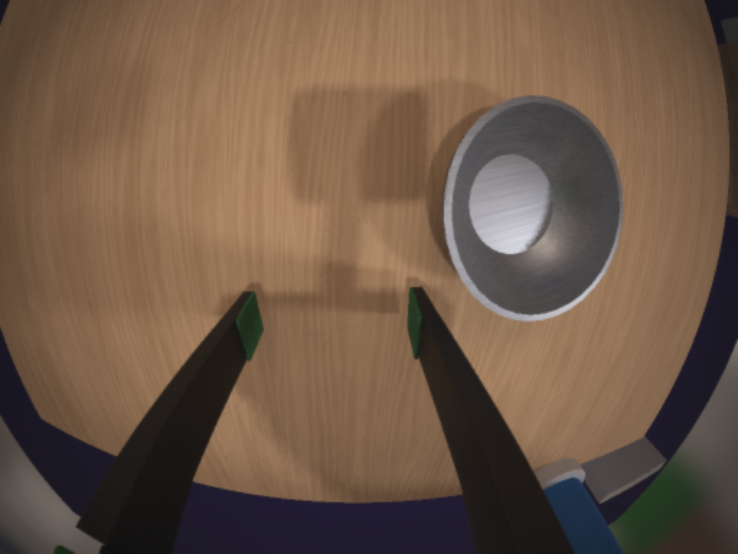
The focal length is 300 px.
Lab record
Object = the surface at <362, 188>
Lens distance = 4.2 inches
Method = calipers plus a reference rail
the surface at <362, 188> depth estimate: 4.2 inches
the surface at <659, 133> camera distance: 3.9 inches
